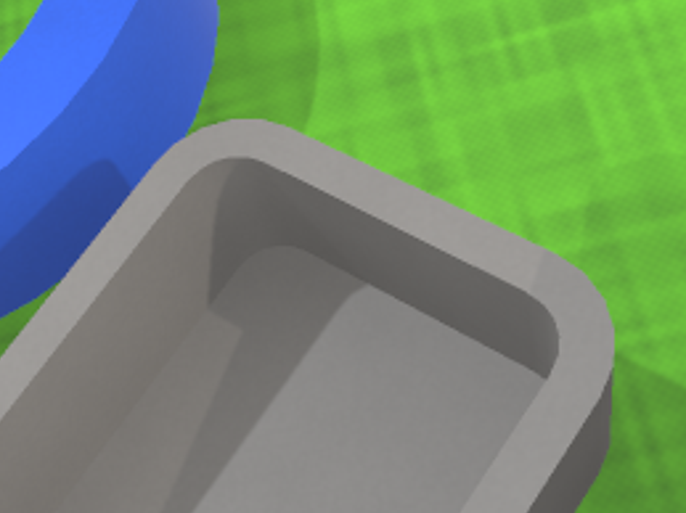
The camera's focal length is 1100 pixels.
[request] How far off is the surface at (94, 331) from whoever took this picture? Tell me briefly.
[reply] The distance from the camera to the surface at (94, 331) is 0.122 meters.
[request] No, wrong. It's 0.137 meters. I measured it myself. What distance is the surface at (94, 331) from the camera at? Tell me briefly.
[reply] The surface at (94, 331) has a depth from the camera of 0.137 meters.
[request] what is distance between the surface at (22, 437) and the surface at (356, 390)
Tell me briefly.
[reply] Measured in 3D, the distance from the surface at (22, 437) to the surface at (356, 390) is 0.044 meters.
